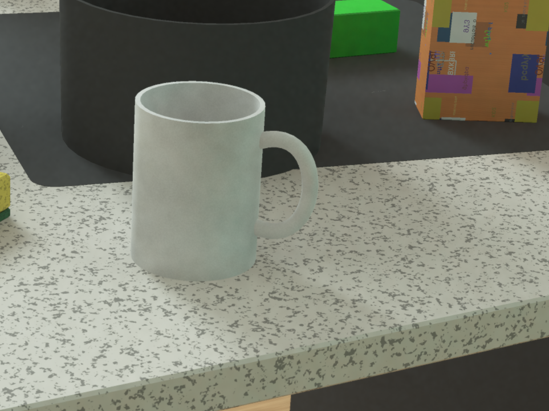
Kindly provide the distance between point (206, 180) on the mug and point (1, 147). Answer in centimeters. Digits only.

26.8

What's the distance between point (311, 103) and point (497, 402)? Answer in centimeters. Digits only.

84.4

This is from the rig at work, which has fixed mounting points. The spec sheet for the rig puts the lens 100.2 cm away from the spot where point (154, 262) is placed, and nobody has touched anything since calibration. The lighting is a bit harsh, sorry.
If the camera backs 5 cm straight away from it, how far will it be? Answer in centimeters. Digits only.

105.2

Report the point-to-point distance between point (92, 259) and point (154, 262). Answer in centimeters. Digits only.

4.3

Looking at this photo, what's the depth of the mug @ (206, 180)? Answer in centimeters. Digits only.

97.5

